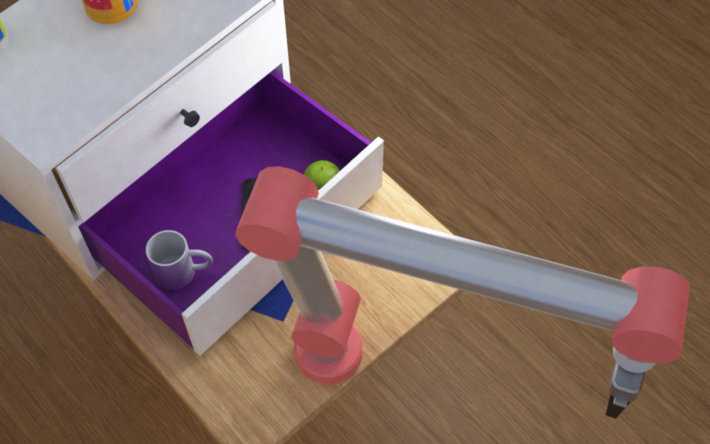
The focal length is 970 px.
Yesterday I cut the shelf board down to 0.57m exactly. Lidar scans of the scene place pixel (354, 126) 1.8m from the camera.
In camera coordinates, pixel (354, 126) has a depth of 1.8m.
